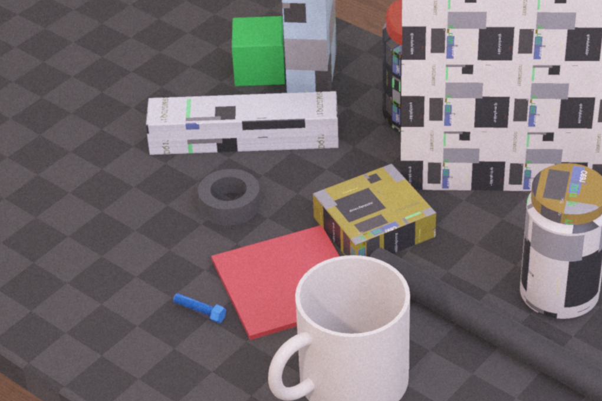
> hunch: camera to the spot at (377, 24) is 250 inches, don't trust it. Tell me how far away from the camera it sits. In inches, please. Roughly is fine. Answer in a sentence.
The camera is 119 inches from the spot at (377, 24).
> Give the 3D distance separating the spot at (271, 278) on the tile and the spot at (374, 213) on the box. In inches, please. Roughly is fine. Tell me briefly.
Approximately 4 inches.
